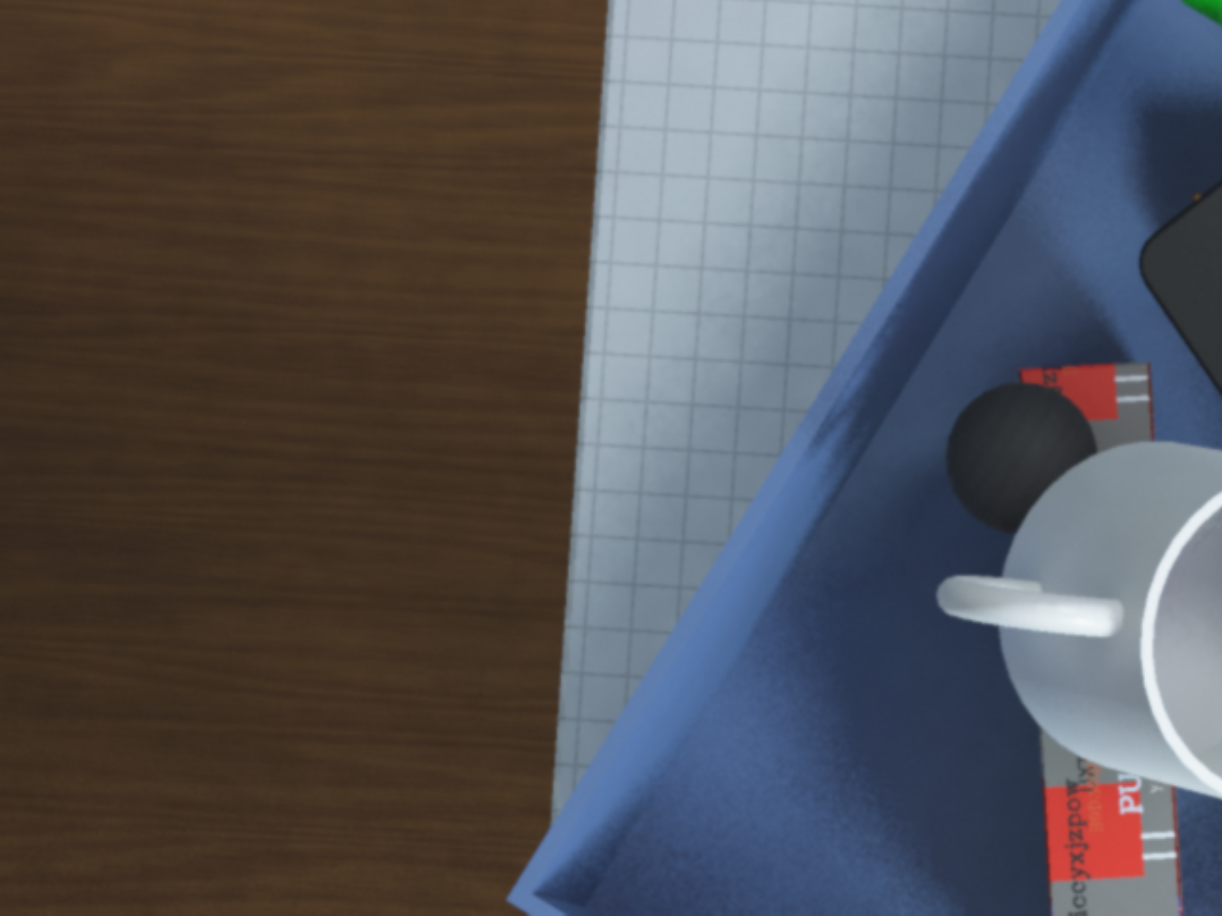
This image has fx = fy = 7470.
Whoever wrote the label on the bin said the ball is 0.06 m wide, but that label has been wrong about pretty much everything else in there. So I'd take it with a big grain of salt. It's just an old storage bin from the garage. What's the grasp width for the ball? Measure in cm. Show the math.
Depth ≈ 203.5 cm
Edge pixels: (959, 500), (1065, 397)
Span in pixels = √((1065 - 959)² + (500 - 397)²) = 148 px
Physical span = depth · span in pixels / focal length = 203.5 · 148 / 7470 = 4.0 cm
